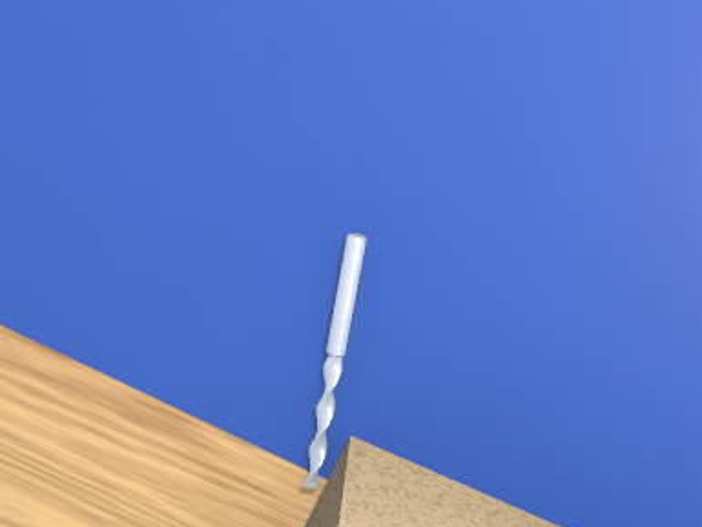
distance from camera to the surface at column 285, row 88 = 19 centimeters
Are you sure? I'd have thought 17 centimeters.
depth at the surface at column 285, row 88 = 19 centimeters
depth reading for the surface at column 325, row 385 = 20 centimeters
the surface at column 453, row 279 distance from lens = 19 centimeters
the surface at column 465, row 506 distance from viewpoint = 20 centimeters
